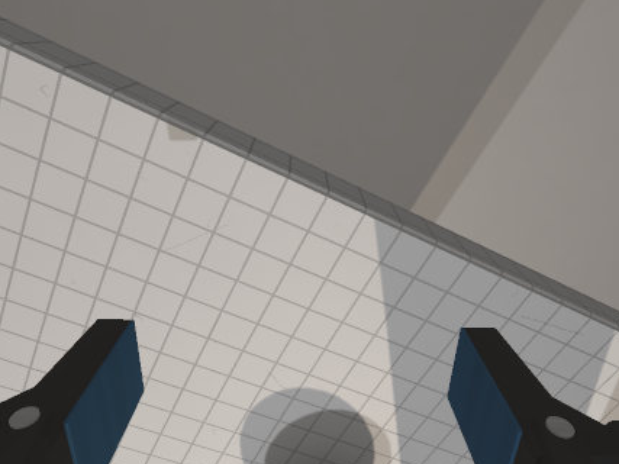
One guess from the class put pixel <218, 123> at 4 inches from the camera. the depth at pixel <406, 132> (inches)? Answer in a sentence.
The z-distance from the camera to pixel <406, 132> is 38 inches.

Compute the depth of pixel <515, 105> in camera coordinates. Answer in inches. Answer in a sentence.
In camera coordinates, pixel <515, 105> has a depth of 37 inches.

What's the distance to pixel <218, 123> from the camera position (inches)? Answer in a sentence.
The camera sees pixel <218, 123> at a depth of 7 inches.

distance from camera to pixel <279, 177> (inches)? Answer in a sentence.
Seen from the camera, pixel <279, 177> lies at a depth of 6 inches.

